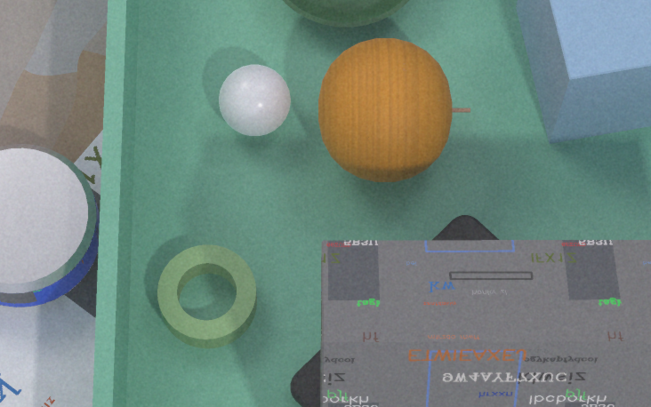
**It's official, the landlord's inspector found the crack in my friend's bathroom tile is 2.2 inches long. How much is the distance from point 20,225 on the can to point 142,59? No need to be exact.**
around 5 inches

